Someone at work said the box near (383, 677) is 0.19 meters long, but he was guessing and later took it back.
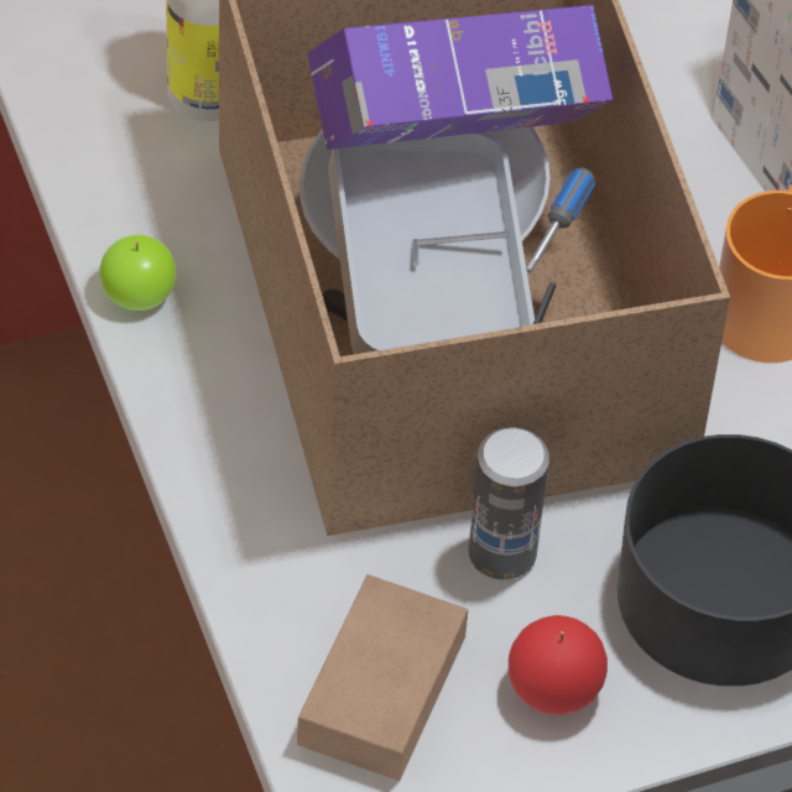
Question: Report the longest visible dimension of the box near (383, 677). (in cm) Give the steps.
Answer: Depth ~ 264.5 cm
Edges: (343, 760), (420, 592)
Apparent span = sqrt((420 - 343)**2 + (760 - 592)**2) = 185 px
Focal length ~ 3570 px
Real span = depth * apparent span / focal length = 264.5 * 185 / 3570 = 13.7 cm
